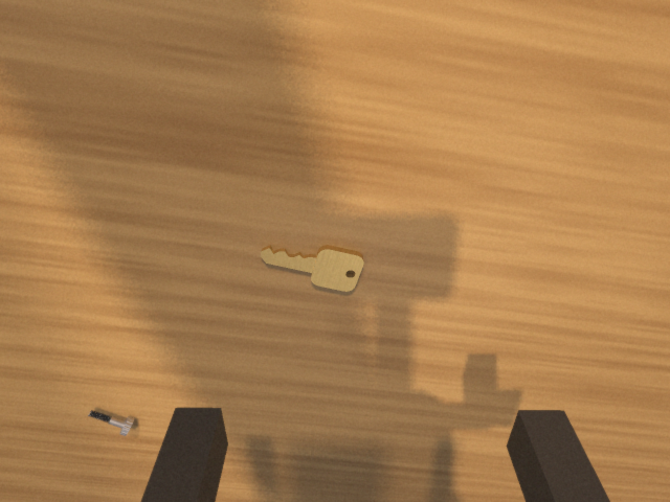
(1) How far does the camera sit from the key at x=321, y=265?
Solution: The camera is separated from the key at x=321, y=265 by 18.6 cm.
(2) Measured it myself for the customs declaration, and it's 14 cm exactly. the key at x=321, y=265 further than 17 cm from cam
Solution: nope
